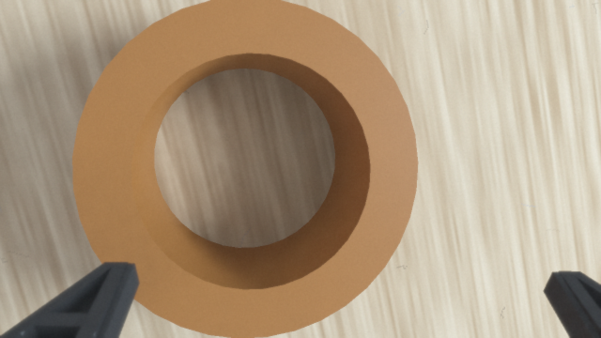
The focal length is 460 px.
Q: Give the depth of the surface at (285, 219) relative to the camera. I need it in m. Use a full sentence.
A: The range from the camera to the surface at (285, 219) is 0.198 m.
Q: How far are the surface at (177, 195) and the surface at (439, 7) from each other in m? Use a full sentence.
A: A straight line from the surface at (177, 195) to the surface at (439, 7) would be 0.139 m long.
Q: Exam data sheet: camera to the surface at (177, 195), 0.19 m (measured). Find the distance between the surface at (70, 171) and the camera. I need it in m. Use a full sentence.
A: Seen from the camera, the surface at (70, 171) lies at a depth of 0.182 m.
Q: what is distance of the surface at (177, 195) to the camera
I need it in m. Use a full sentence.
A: The surface at (177, 195) sits 0.19 m from the camera.
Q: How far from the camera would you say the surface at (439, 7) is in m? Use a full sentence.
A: The depth of the surface at (439, 7) is 0.2 m.
